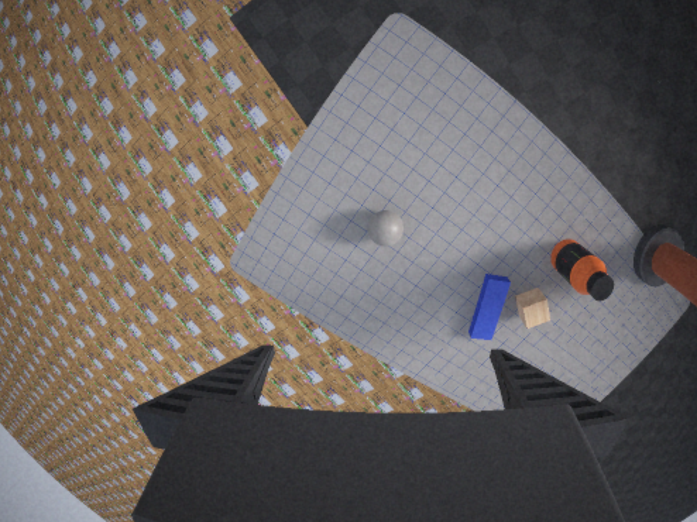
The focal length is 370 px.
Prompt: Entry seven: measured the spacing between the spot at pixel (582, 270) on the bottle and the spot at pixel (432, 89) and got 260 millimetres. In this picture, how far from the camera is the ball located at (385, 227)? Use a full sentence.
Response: The ball located at (385, 227) has a depth from the camera of 387 millimetres.

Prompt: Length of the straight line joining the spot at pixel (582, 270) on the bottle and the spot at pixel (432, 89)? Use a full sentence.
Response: Measured in 3D, the distance from the spot at pixel (582, 270) on the bottle to the spot at pixel (432, 89) is 260 millimetres.

